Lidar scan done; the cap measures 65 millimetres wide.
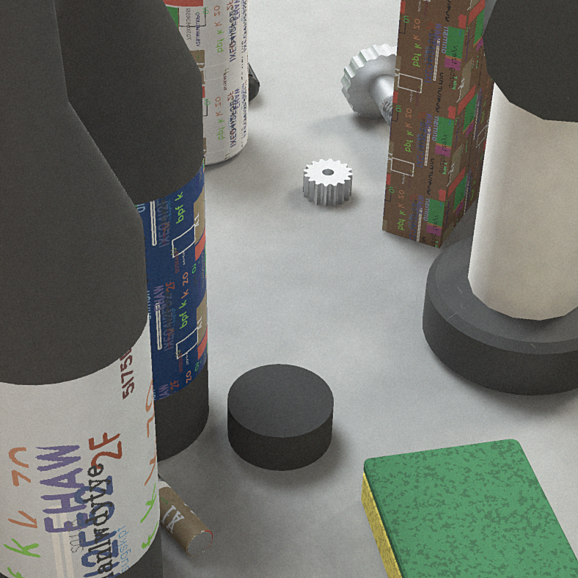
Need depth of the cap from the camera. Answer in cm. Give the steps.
Actual span = 6.5 cm (your figure)
Edge pixels: (227, 417), (332, 417)
Span in pixels = 332 - 227 = 105 px
Focal length ≈ 1330 px
Distance from the camera = focal length × actual span / span in pixels = 1330 × 6.5 / 105 = 82.3 cm
